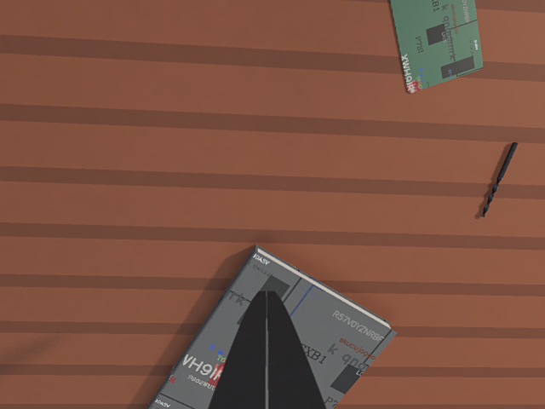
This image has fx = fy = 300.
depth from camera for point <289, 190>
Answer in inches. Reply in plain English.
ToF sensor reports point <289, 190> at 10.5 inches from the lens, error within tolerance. 10.5 inches from the camera.
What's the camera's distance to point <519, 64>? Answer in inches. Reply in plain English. That's 9.7 inches.
